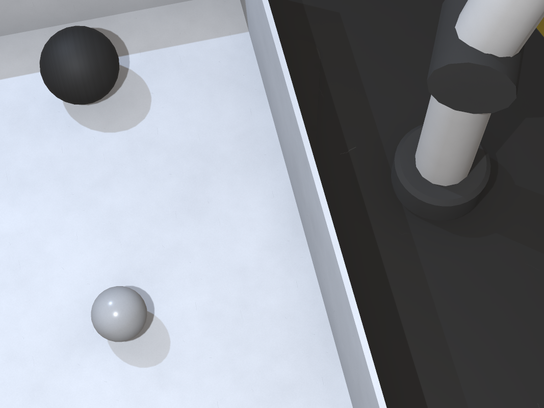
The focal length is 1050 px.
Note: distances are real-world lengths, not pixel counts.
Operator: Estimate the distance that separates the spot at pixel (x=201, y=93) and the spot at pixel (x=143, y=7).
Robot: Looks like 10.6 centimetres.
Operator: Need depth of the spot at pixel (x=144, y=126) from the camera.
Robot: Roughly 90.7 centimetres.
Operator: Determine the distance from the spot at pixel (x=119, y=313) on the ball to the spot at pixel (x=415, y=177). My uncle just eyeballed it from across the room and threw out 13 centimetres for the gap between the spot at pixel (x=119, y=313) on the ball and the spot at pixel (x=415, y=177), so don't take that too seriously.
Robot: About 26.1 centimetres apart.
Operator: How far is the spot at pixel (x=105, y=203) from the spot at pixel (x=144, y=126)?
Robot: Just about 7.9 centimetres.
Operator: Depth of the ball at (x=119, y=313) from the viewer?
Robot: 78.8 centimetres or so.
